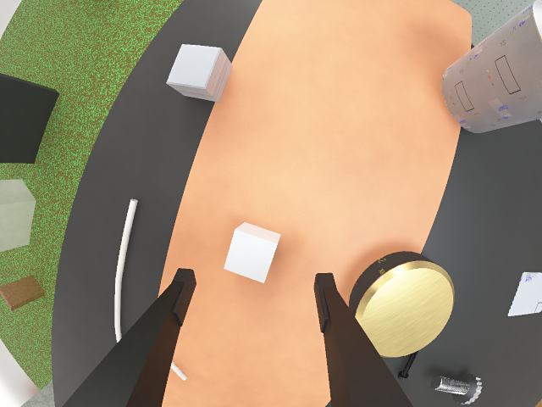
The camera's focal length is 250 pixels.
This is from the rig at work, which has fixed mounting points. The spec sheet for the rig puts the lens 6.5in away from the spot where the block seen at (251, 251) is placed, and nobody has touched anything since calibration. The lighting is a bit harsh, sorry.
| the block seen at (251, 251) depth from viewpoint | 6.5in. |
